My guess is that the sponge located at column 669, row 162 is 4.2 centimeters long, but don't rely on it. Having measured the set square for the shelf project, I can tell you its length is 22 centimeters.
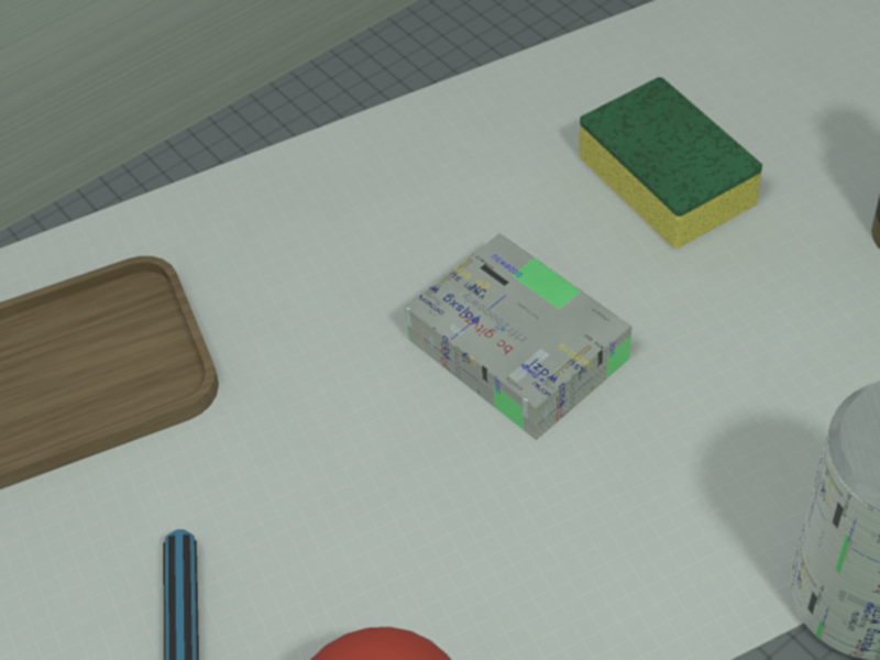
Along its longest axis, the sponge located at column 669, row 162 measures 9.4 centimeters.
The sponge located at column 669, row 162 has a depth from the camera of 77.4 centimeters.
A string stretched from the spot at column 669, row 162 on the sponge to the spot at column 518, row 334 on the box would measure 13.9 centimeters.
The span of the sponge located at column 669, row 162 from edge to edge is 6.5 centimeters.
